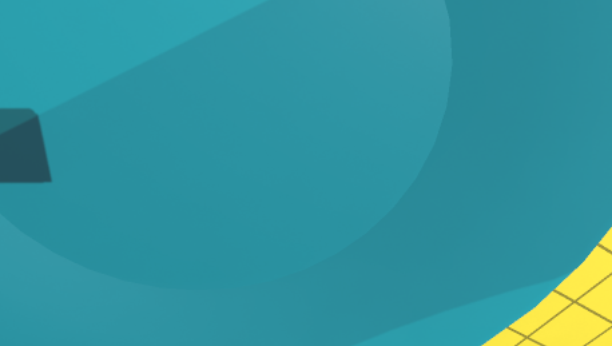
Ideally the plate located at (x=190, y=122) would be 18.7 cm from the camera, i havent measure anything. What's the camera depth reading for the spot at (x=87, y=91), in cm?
around 16.5cm
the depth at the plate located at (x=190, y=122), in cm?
around 17.3cm
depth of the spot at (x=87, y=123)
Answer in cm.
around 17cm
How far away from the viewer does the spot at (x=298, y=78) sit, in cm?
around 16.9cm
